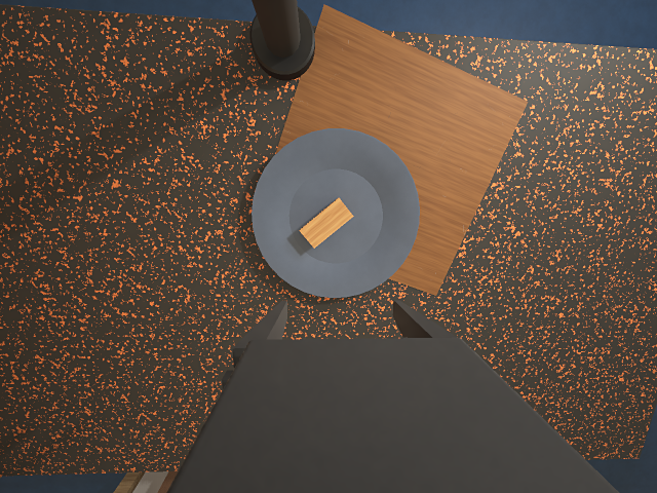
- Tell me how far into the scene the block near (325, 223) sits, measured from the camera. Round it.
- Approx. 0.39 meters
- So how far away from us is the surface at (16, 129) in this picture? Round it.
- Approx. 0.36 meters
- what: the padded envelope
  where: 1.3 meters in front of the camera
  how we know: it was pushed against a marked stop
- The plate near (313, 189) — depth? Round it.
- Approx. 0.39 meters
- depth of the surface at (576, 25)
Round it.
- Approx. 1.13 meters
